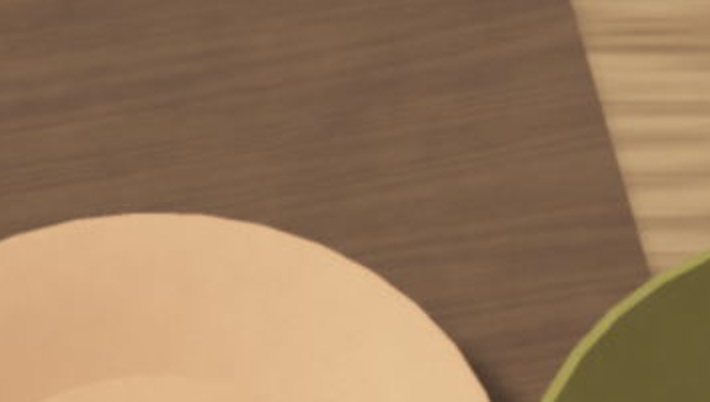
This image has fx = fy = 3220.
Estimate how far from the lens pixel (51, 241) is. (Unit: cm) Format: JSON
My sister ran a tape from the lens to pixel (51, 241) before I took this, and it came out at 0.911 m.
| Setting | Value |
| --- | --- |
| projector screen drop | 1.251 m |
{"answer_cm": 91.1}
